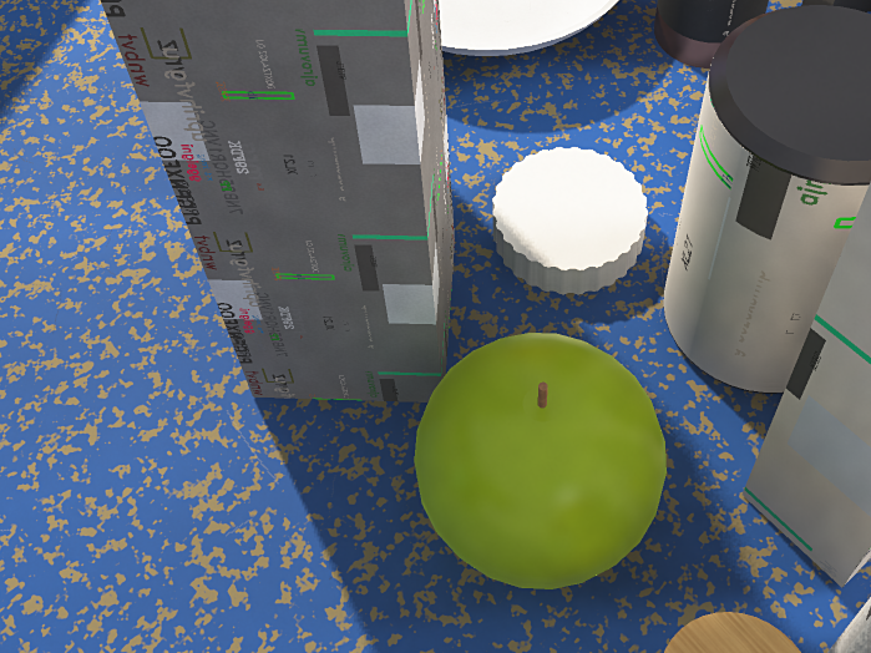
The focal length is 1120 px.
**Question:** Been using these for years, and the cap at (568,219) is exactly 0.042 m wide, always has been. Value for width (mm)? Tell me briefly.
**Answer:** The answer is 42 millimetres.

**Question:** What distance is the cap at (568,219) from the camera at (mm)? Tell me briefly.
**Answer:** 309 millimetres from the camera.

